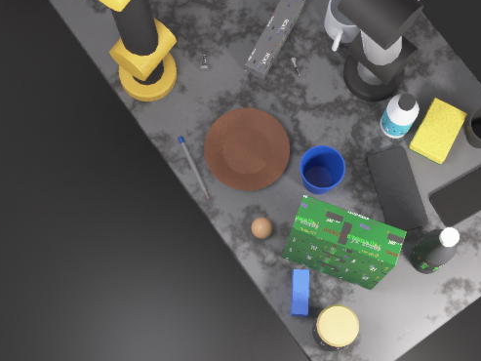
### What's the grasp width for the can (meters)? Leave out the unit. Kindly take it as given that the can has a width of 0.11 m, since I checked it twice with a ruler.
0.11

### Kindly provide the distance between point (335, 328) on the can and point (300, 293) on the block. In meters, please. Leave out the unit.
0.15

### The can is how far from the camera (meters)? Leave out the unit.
2.64

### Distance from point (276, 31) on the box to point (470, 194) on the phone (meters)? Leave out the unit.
0.65

